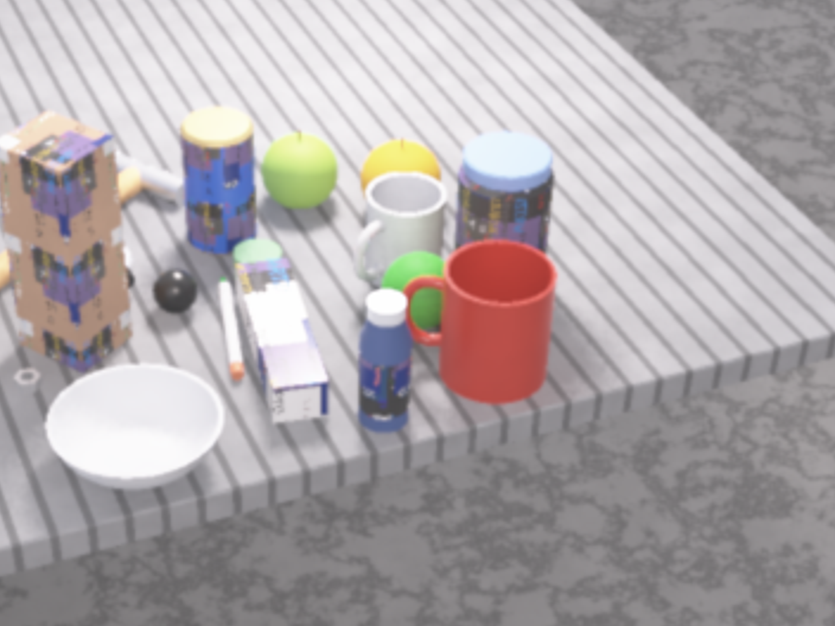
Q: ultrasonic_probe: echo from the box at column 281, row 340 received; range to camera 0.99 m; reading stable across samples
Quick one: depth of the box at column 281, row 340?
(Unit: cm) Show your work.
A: Distance from the camera = 99.0 cm, as given
There's nothing to calculate: the depth is 99.0 cm.
